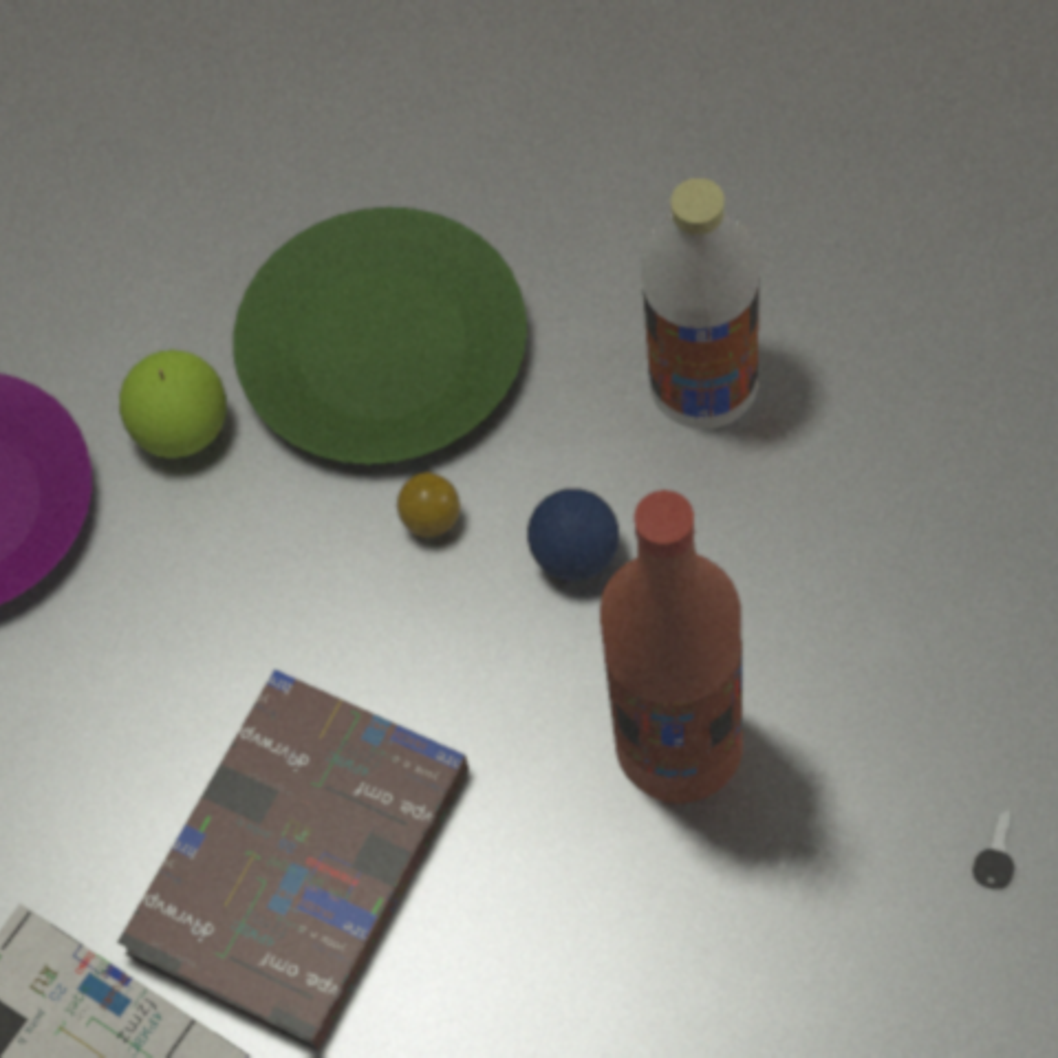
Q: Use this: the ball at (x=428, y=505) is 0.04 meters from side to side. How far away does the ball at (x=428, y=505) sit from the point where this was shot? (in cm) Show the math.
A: Actual size ≈ 4.0 cm (as stated)
Endpoints: (397, 505), (459, 505)
Size in the image = 459 − 397 = 62 px
Focal length ≈ 2750 px
Depth = focal length × actual size / size in the image = 2750 × 4.0 / 62 = 177.4 cm
